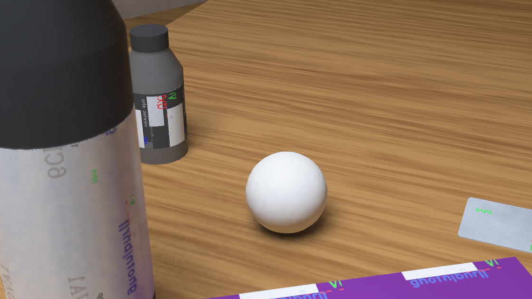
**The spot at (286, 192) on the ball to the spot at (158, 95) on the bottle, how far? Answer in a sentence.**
A straight line from the spot at (286, 192) on the ball to the spot at (158, 95) on the bottle would be 150 mm long.

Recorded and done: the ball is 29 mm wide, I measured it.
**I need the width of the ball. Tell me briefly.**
The width across the ball works out to 29 mm.

